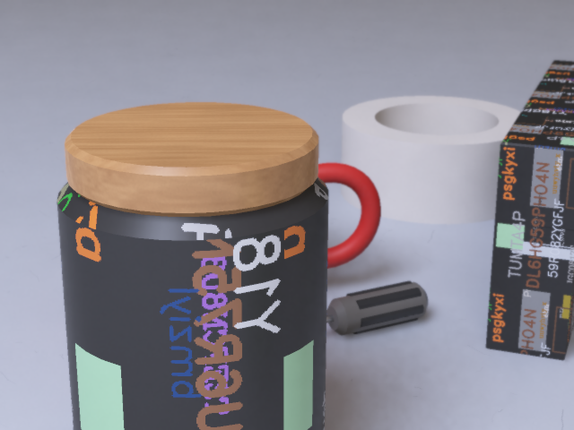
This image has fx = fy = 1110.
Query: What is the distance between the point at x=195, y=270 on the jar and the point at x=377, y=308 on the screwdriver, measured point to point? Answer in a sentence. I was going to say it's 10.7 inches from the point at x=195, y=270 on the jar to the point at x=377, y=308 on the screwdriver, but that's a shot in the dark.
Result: A straight line from the point at x=195, y=270 on the jar to the point at x=377, y=308 on the screwdriver would be 7.8 inches long.
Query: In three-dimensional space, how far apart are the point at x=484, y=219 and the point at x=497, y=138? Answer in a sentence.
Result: As the crow flies, the point at x=484, y=219 to the point at x=497, y=138 is 1.9 inches.
